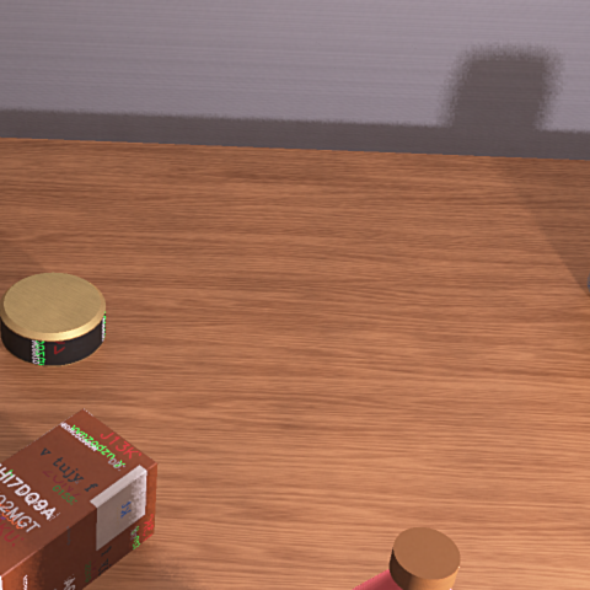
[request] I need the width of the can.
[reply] approximately 3.2 inches
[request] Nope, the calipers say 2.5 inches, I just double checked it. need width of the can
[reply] 2.5 inches
